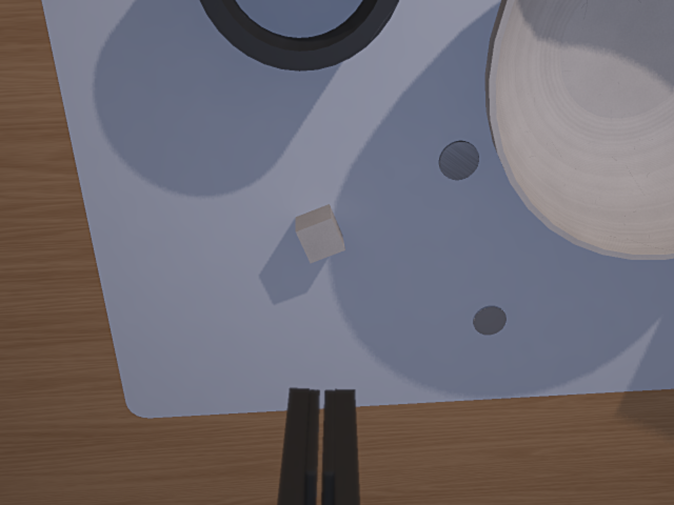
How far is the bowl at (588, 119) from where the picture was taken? 349 mm
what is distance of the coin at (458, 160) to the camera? 358 mm
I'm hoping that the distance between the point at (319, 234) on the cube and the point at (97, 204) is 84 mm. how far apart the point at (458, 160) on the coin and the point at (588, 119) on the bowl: 75 mm
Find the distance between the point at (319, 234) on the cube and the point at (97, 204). 129 mm
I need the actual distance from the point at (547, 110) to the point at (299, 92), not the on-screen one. 137 mm
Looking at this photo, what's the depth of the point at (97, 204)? 358 mm
